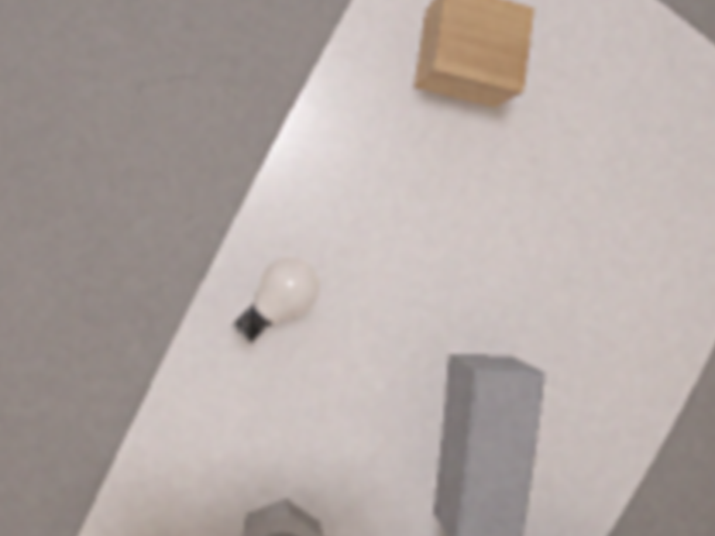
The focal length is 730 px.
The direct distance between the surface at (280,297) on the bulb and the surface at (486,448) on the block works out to 9.4 cm.
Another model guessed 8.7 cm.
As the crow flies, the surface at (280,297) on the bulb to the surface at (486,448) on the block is 9.4 cm.
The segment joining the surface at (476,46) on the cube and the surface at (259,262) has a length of 11.7 cm.
